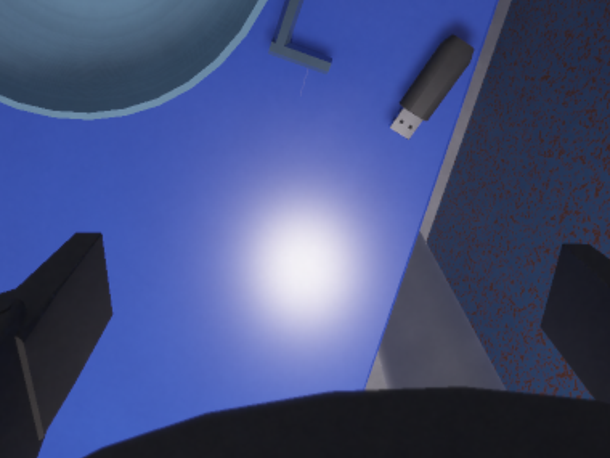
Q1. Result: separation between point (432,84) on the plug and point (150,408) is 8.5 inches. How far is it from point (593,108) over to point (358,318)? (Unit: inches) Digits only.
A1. 17.1

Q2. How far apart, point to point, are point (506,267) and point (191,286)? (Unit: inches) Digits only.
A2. 20.4

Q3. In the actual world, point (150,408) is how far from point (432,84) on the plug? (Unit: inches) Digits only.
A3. 8.5

